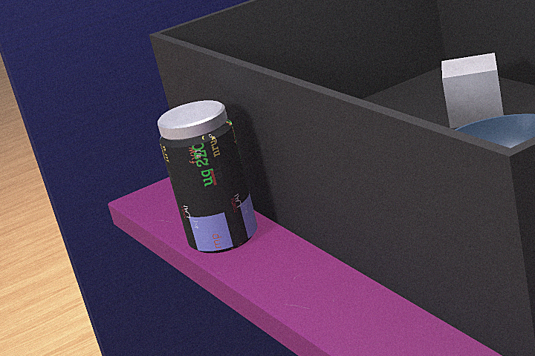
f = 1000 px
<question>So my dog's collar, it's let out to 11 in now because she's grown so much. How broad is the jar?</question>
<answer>The jar: about 2.7 in.</answer>
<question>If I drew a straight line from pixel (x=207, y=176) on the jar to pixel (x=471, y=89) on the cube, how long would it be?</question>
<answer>roughly 13.4 in</answer>
